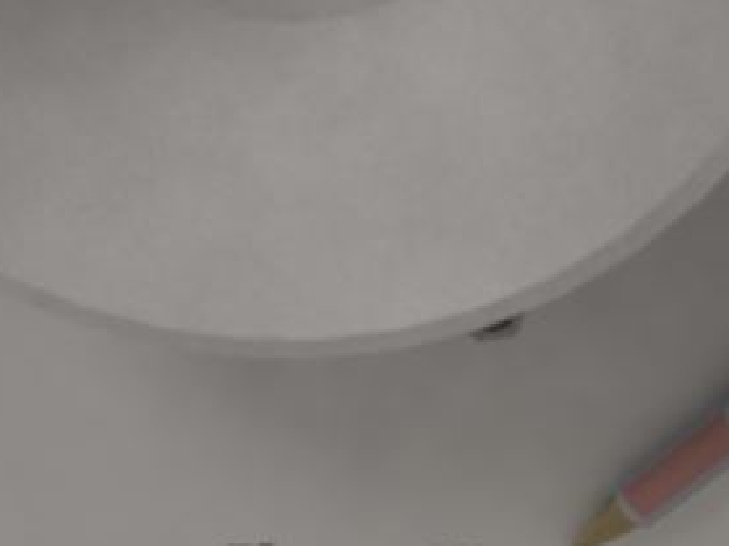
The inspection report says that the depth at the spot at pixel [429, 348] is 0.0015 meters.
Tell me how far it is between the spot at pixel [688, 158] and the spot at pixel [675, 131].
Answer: 0.004 meters.
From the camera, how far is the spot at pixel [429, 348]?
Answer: That 0.0015 meters doesn't fit this picture. I'd estimate 0.194 meters.
